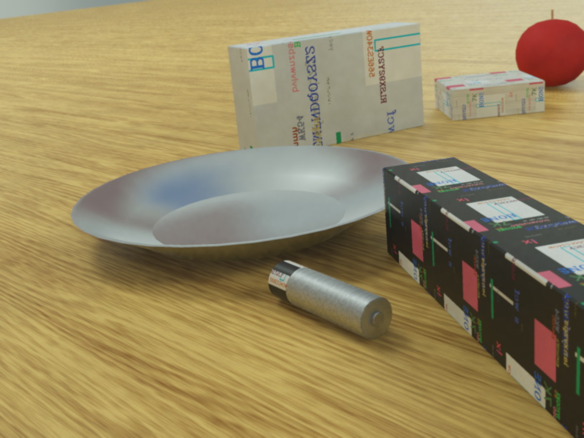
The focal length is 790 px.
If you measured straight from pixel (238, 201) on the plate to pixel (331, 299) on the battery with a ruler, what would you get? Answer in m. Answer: 0.202
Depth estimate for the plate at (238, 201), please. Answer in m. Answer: 0.525
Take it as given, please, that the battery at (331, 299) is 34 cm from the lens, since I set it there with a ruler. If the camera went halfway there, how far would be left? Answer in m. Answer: 0.17
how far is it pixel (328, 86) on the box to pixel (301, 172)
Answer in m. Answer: 0.136
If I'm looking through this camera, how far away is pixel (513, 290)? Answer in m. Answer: 0.281
